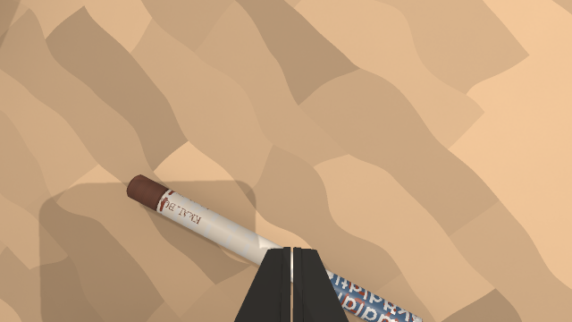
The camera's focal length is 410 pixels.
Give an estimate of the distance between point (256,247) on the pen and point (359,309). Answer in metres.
0.044
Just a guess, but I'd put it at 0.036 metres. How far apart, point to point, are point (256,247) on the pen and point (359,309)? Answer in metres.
0.044
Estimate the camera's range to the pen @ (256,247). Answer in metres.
0.151
